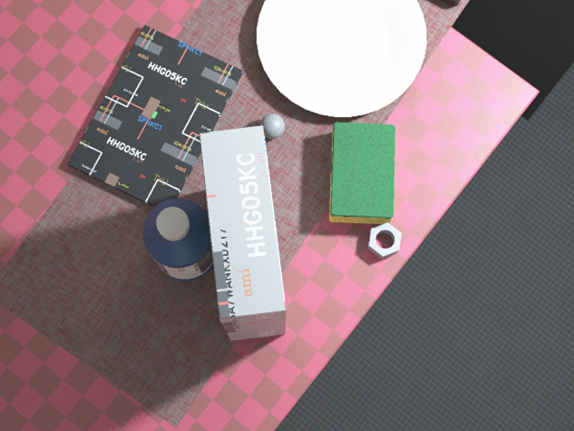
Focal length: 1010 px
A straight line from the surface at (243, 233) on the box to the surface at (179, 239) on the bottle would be 9.4 cm long.
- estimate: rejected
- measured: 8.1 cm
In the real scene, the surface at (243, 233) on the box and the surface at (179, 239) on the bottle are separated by 8.1 cm, point to point.
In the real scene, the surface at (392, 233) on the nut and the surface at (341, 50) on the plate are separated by 18.7 cm, point to point.
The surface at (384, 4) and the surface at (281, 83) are 13 cm apart.
